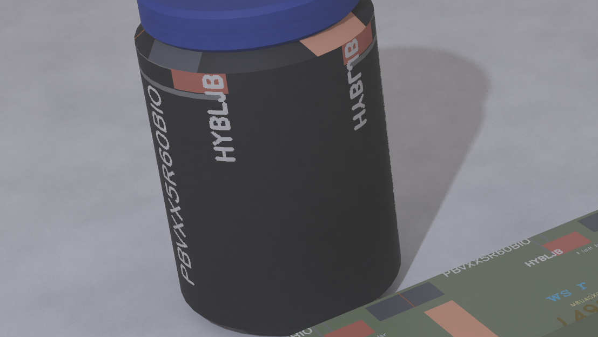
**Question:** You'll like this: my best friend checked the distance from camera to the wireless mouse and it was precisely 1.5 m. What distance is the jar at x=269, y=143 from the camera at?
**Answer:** 0.545 m

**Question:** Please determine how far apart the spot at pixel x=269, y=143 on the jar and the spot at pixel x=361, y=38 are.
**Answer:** 0.047 m

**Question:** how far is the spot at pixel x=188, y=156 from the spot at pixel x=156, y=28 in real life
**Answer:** 0.045 m

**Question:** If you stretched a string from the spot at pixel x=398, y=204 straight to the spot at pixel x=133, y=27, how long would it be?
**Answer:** 0.252 m

